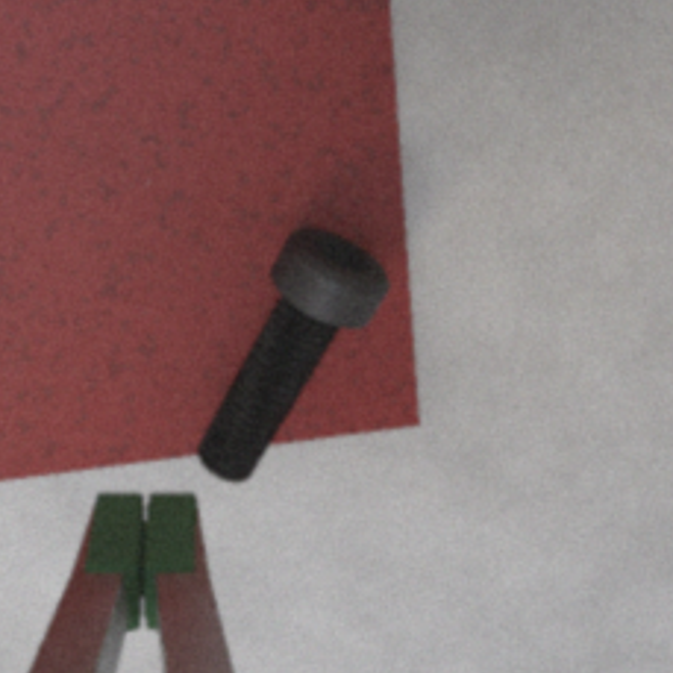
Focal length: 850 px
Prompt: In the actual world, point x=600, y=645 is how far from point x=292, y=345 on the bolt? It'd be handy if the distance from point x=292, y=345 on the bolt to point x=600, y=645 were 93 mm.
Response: 162 mm

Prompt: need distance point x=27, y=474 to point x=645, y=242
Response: 165 mm

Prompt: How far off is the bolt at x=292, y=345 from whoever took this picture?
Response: 188 mm

